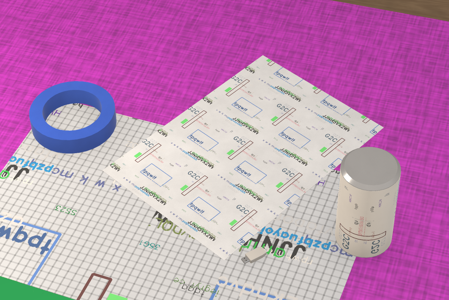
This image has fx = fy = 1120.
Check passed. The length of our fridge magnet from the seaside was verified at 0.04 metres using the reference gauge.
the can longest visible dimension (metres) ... 0.13
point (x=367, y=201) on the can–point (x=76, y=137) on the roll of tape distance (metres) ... 0.39
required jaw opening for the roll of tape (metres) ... 0.11
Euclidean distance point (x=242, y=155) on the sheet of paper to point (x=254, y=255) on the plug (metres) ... 0.17
